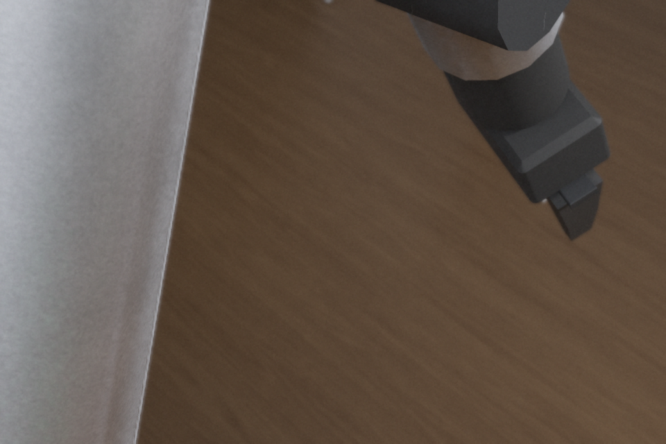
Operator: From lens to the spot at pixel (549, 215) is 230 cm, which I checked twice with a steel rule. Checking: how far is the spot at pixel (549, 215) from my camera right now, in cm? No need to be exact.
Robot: 230
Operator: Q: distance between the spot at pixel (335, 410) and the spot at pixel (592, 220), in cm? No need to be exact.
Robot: 128
